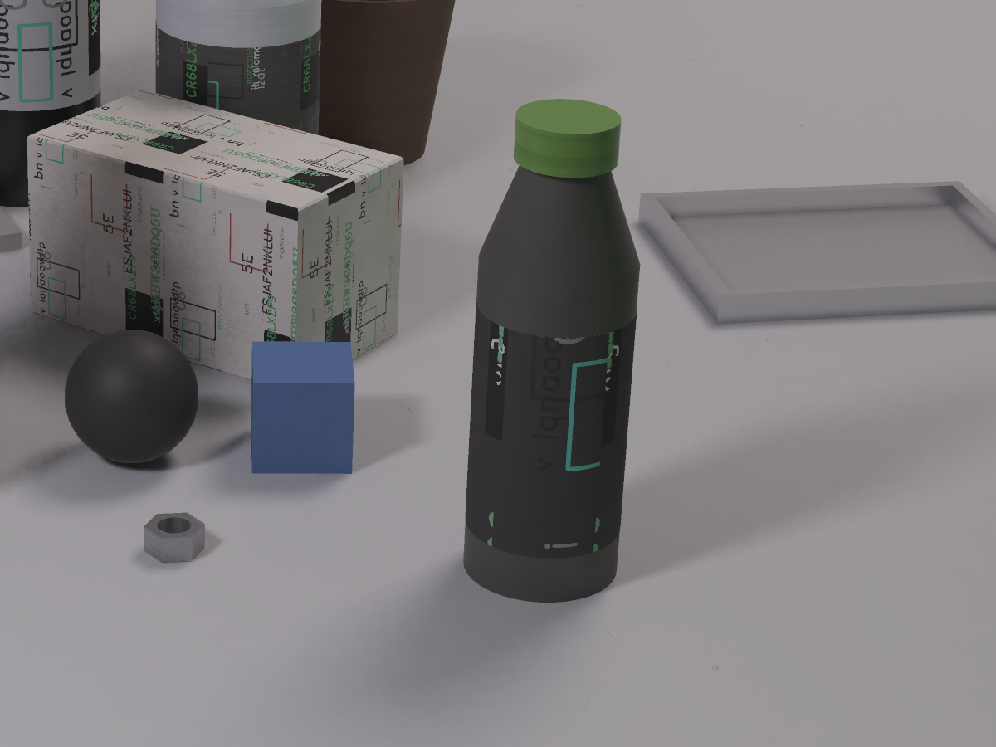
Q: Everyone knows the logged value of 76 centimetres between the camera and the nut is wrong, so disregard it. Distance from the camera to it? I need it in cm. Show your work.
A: True size ≈ 1.8 cm
Edges: (144, 537), (204, 537)
Apparent size = 204 − 144 = 60 px
Focal length ≈ 2810 px
Distance = focal length × true size / apparent size = 2810 × 1.8 / 60 = 84.3 cm
